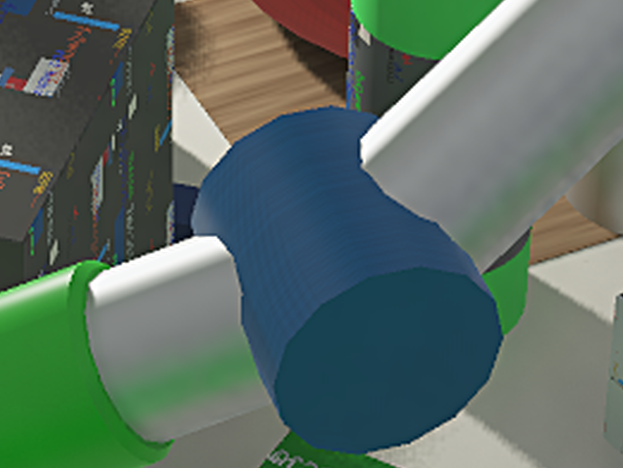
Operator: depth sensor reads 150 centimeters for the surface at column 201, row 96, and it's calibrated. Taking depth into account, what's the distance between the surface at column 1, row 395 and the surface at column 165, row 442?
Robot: About 4.2 centimeters
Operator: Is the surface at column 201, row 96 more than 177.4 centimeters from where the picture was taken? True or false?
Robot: False
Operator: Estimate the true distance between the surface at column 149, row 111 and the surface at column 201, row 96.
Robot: About 20.4 centimeters
